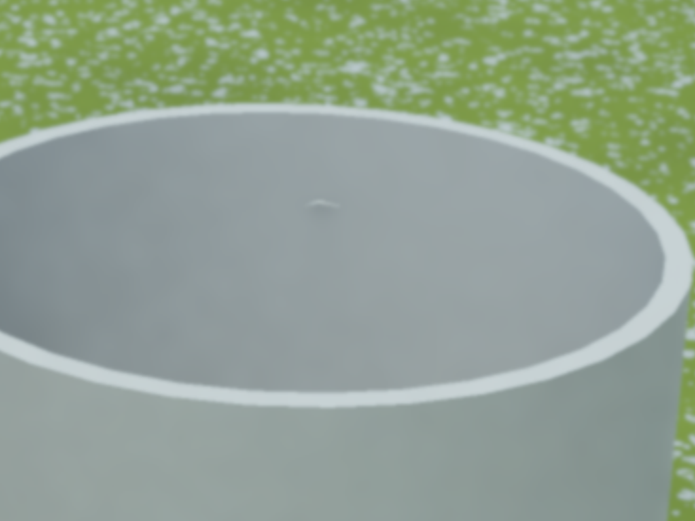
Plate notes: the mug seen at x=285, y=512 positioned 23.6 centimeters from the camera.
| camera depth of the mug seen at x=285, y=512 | 23.6 centimeters |
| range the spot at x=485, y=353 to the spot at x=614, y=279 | 2.8 centimeters |
